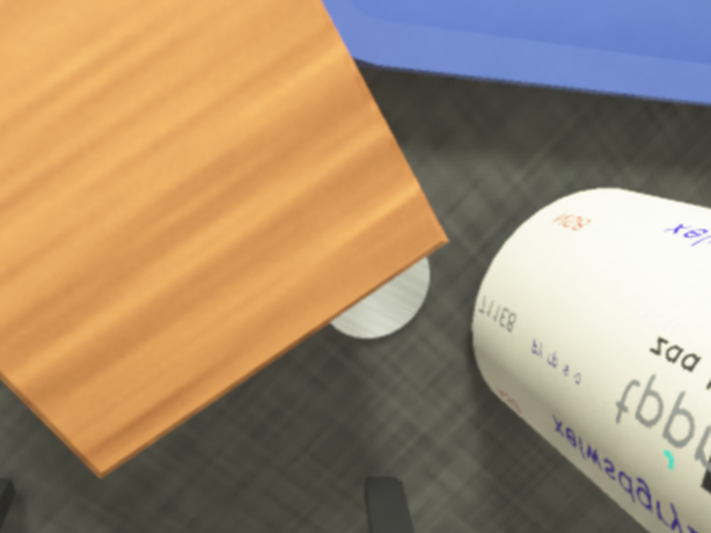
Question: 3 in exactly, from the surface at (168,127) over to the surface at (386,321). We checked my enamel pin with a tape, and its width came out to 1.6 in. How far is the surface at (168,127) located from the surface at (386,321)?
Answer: The answer is 3 in.

